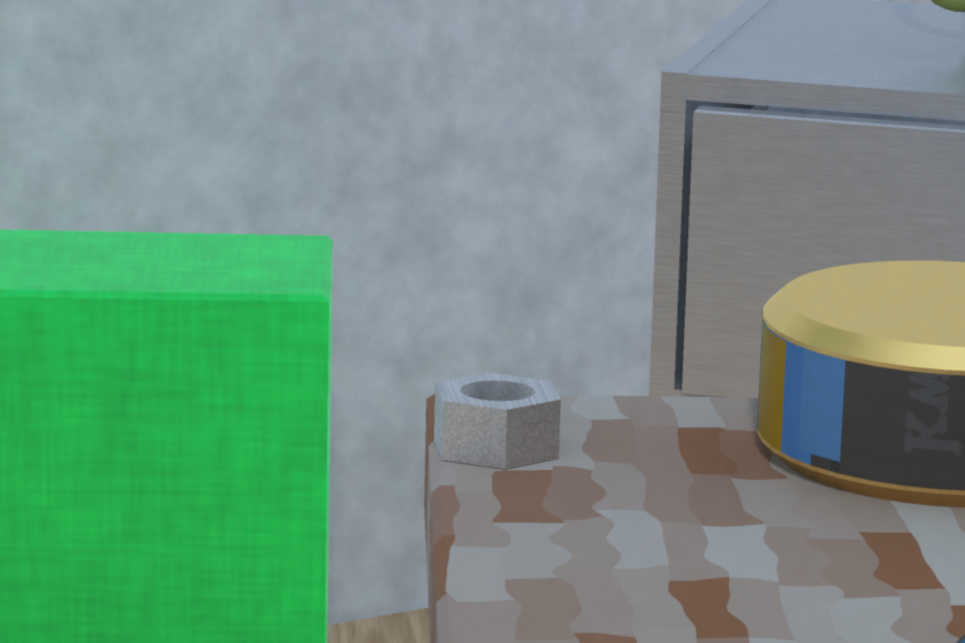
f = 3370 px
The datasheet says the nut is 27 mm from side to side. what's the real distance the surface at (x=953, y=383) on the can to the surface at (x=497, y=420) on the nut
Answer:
98 mm
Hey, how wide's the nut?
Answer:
27 mm
